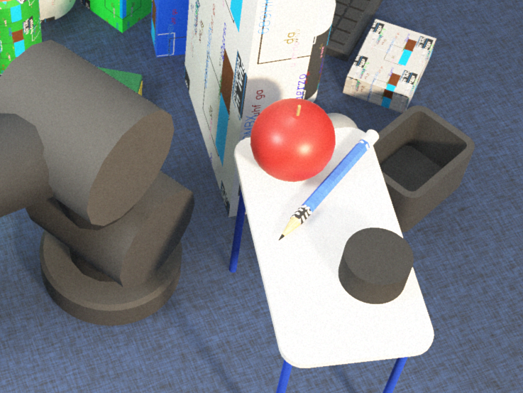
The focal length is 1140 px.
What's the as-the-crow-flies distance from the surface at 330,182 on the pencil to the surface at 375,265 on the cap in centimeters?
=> 10
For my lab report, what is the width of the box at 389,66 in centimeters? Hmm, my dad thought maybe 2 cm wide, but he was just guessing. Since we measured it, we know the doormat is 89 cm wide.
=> 7
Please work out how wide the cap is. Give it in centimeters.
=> 5
